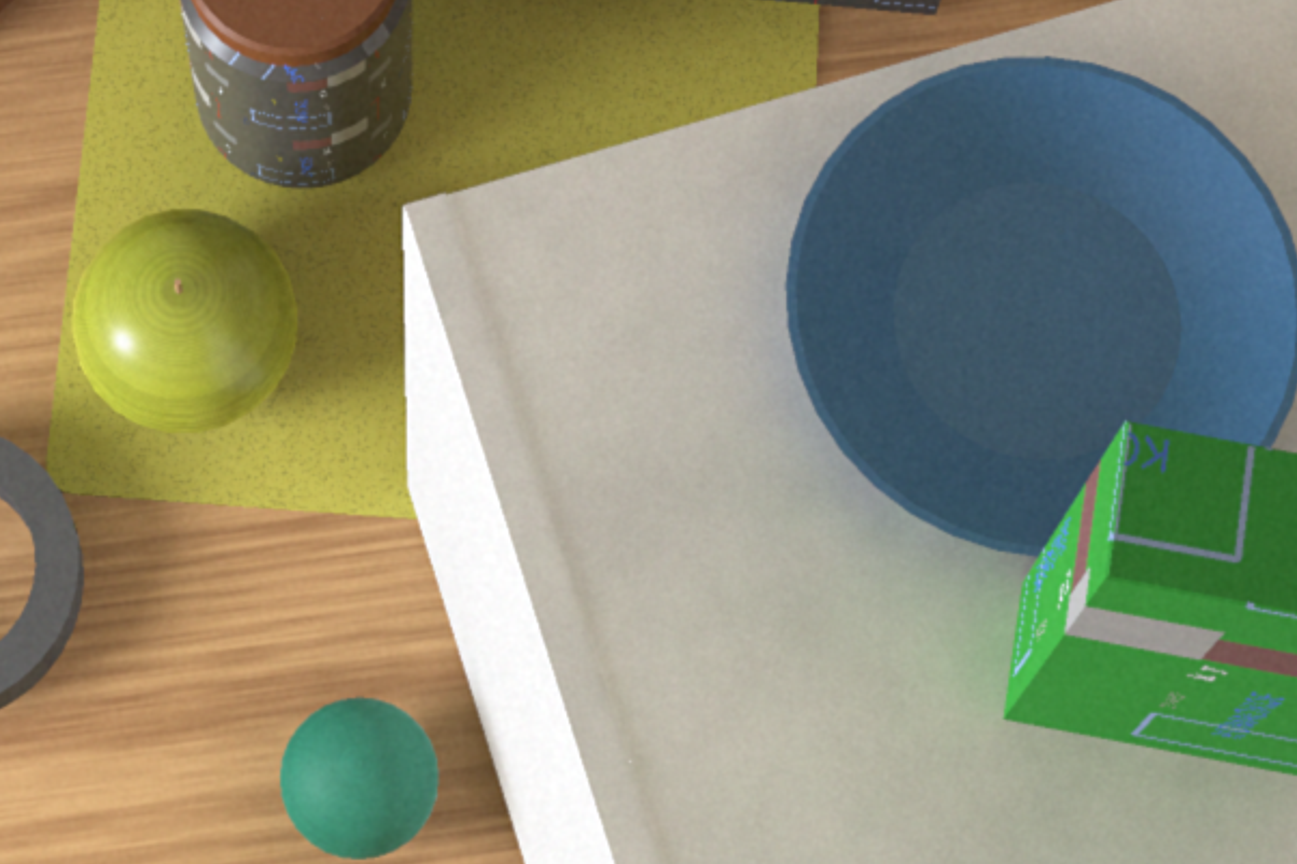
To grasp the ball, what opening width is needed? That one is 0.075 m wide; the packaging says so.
0.075 m
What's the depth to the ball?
Approx. 1.839 m
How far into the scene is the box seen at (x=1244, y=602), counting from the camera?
Approx. 1.256 m
